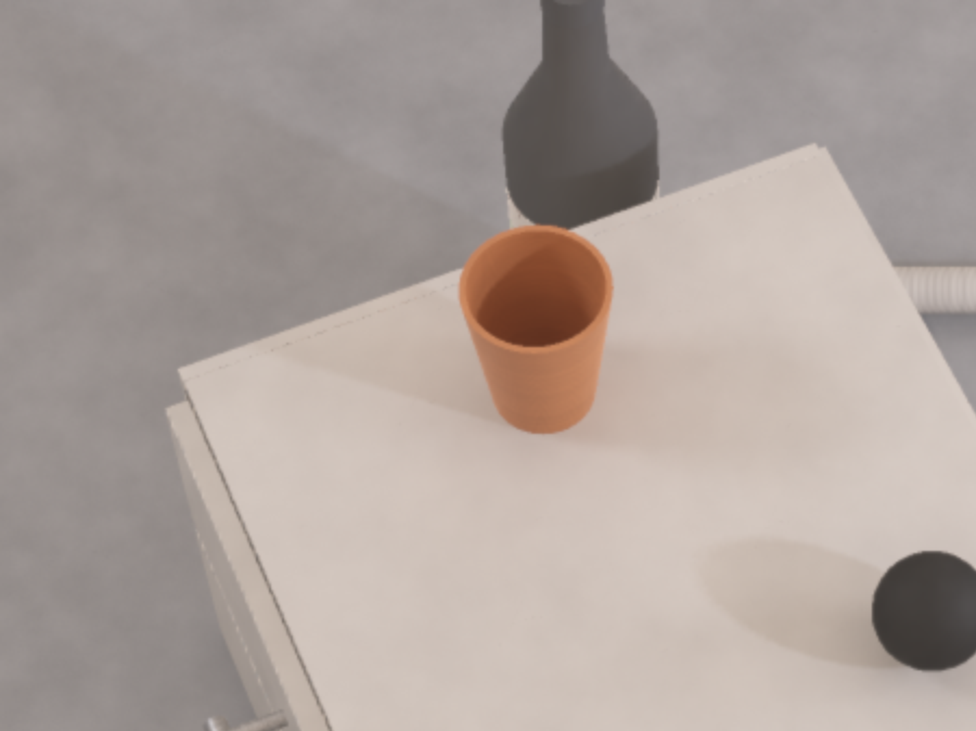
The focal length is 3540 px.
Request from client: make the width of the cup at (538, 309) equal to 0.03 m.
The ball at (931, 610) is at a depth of 1.49 m.
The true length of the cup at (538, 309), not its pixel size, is 0.09 m.
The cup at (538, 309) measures 0.06 m across.
